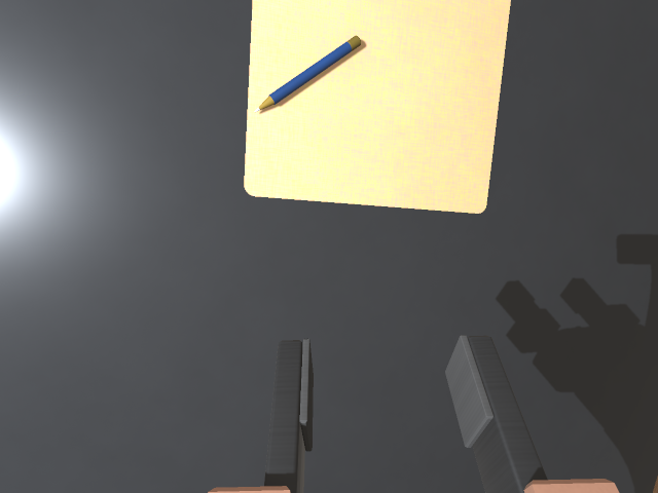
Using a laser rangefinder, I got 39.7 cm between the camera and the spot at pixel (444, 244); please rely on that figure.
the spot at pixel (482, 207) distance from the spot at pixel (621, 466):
44.8 cm
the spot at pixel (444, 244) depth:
39.7 cm
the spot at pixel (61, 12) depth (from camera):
28.4 cm
